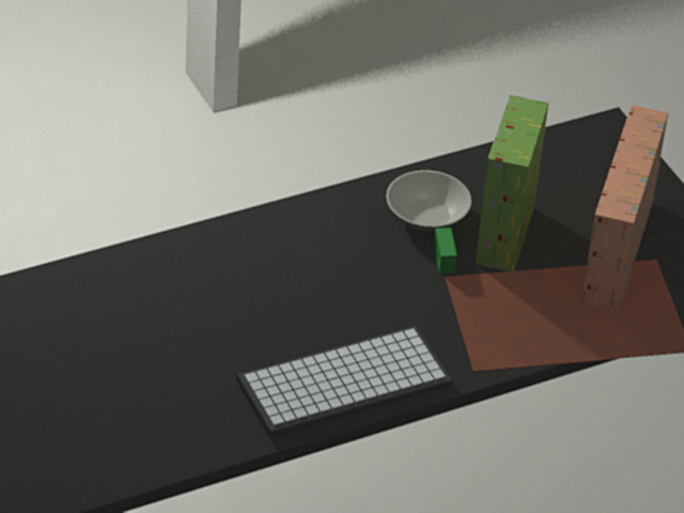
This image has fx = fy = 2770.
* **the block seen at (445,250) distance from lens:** 14.4 ft
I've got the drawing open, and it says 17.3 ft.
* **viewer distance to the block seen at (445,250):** 17.3 ft
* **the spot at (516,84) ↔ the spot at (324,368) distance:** 7.1 ft
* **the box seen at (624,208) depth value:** 16.8 ft
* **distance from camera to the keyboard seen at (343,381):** 16.5 ft
